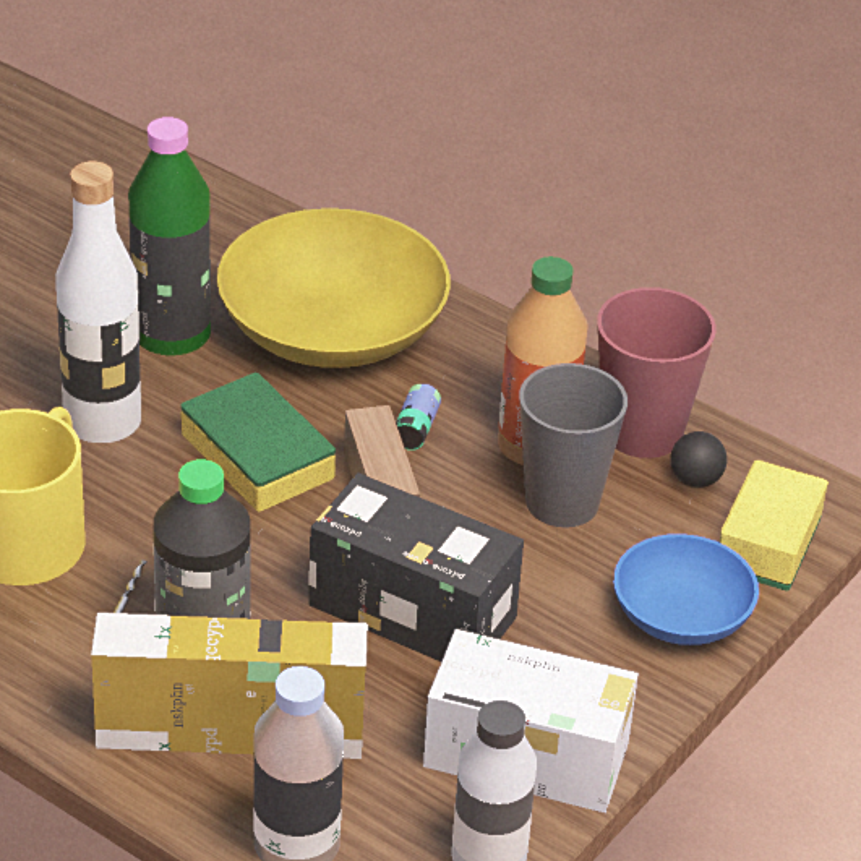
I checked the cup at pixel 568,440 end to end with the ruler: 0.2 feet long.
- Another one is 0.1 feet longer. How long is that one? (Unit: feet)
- That comes to 0.3 feet.
